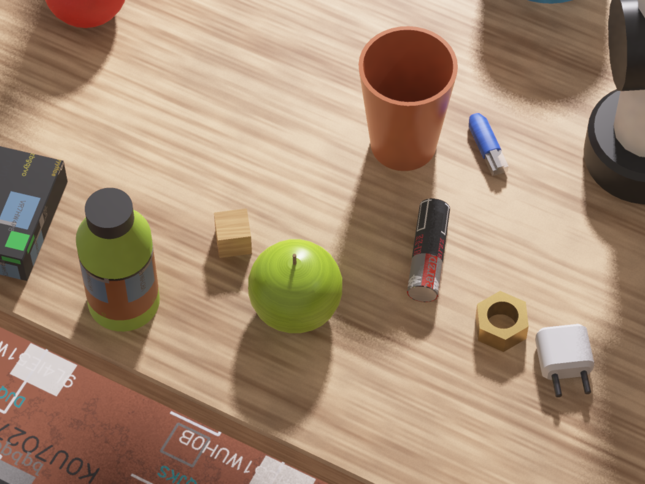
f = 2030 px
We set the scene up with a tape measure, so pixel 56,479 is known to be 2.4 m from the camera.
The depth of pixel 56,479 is 2.4 m.
